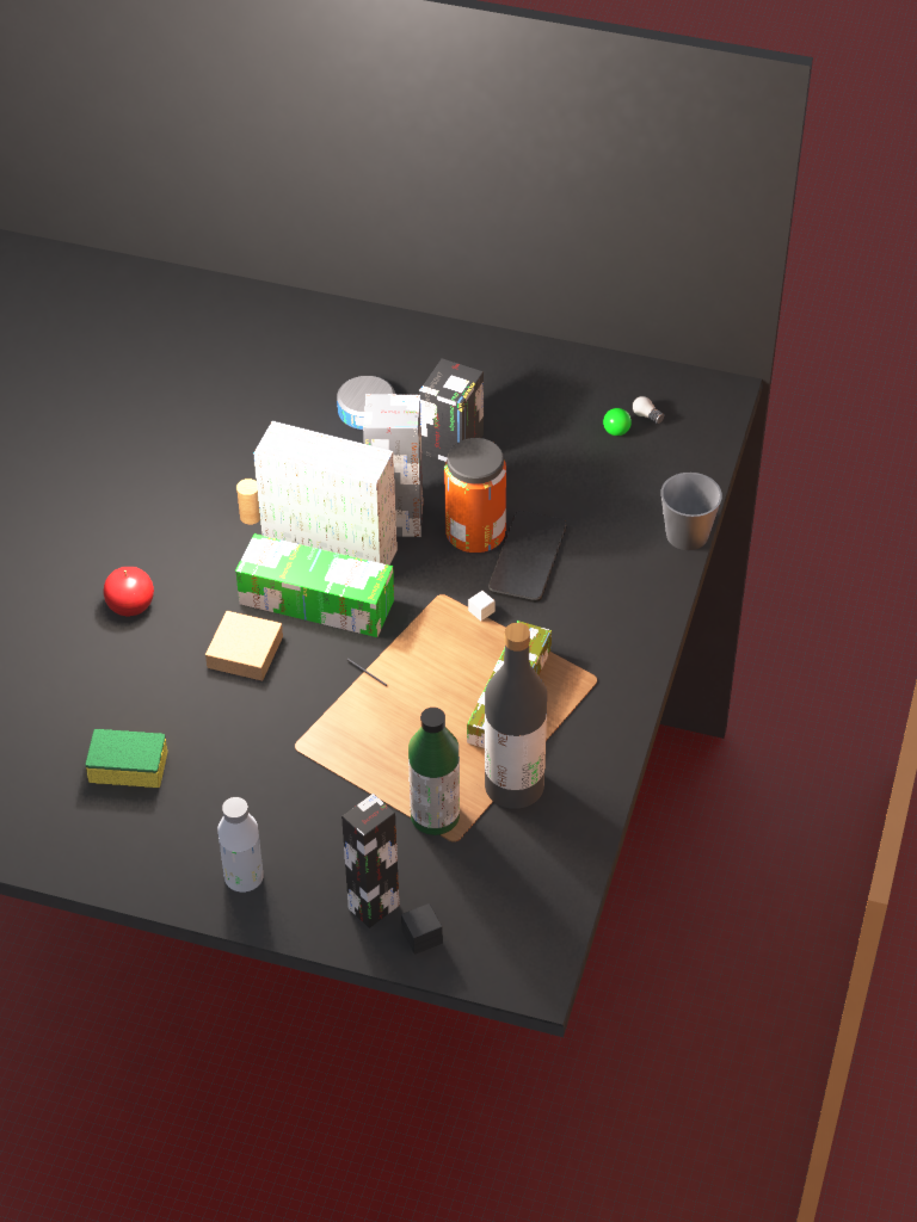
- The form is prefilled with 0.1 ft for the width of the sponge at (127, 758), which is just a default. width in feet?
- I'd put it at 0.2 ft.
